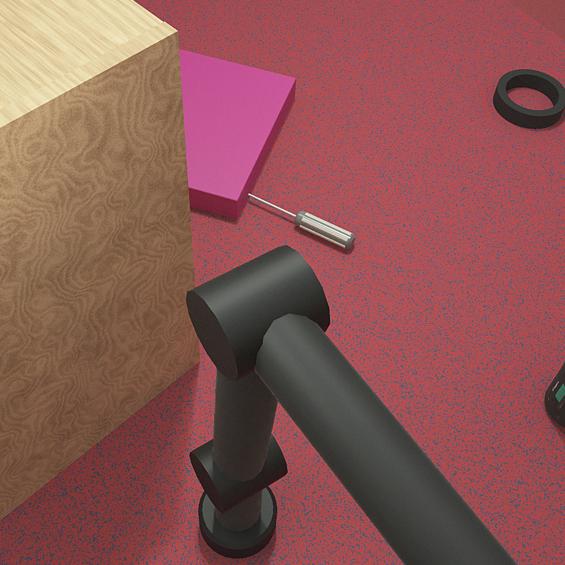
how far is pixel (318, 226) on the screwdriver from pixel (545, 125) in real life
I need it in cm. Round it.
Estimated: 39 cm.
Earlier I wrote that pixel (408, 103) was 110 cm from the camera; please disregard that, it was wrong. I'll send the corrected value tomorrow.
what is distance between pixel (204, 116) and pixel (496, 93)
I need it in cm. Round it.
I'd say 42 cm.
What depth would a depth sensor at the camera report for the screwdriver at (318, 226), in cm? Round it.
The screwdriver at (318, 226) sits about 98 cm away.
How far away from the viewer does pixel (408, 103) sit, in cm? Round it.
115 cm, roughly.
